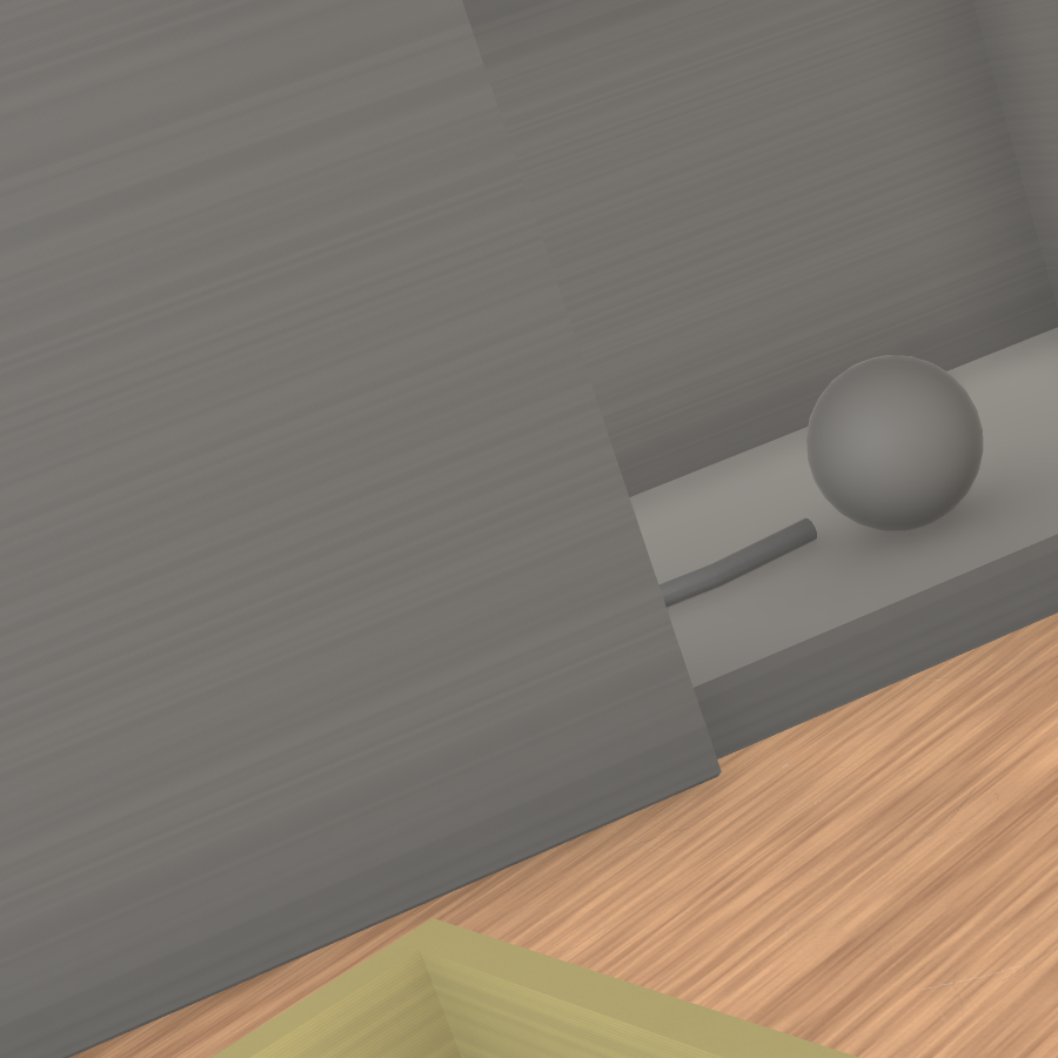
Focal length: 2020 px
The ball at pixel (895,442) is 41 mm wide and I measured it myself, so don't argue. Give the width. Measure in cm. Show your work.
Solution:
Actual span = 4.1 cm (given)
There's nothing to calculate: the width is 4.1 cm.
